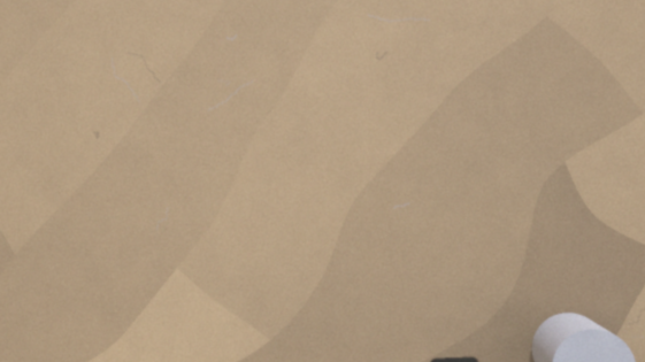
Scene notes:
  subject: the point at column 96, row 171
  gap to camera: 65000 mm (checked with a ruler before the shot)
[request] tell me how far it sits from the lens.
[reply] About 224 mm, going by the photo. Is 65000 mm a typo?
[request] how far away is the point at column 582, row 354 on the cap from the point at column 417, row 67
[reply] 113 mm
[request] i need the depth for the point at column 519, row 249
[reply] 208 mm
